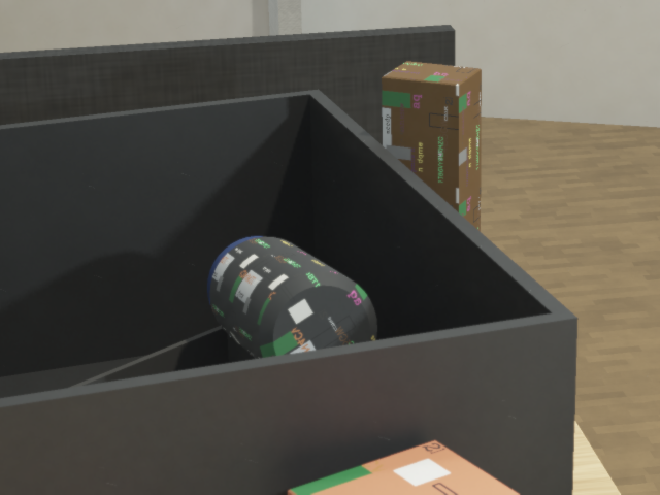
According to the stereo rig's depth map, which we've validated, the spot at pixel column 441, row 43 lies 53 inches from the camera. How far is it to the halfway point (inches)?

26.5 inches

